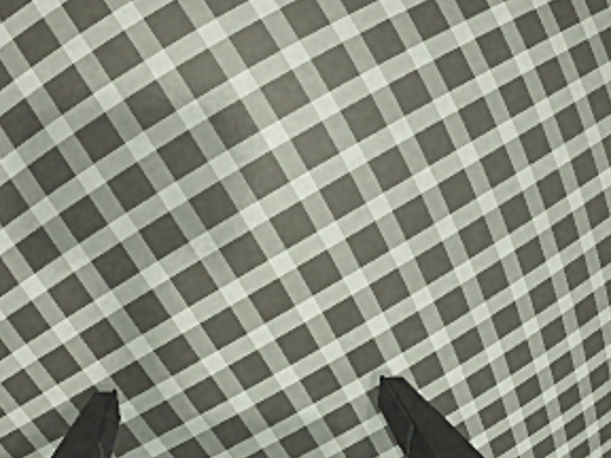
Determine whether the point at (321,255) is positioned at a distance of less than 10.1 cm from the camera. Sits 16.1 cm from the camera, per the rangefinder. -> Nope
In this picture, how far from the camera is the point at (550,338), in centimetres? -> ~18.6 cm
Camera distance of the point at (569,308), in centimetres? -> ~18.5 cm
